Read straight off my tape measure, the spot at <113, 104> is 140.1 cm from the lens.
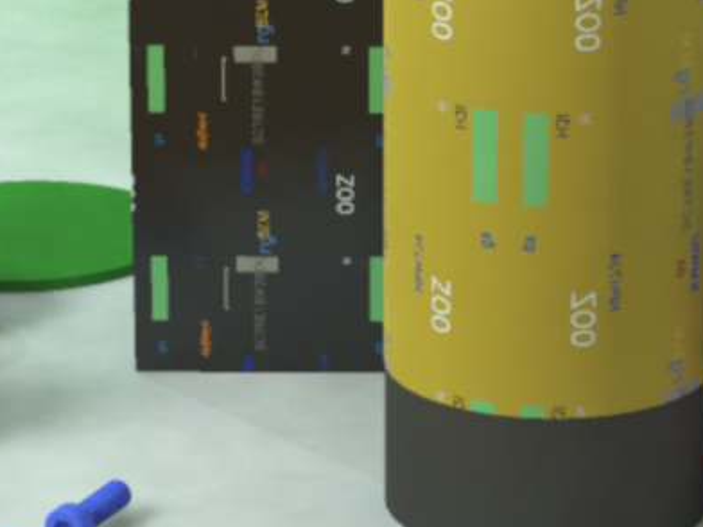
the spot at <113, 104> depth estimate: 140.1 cm
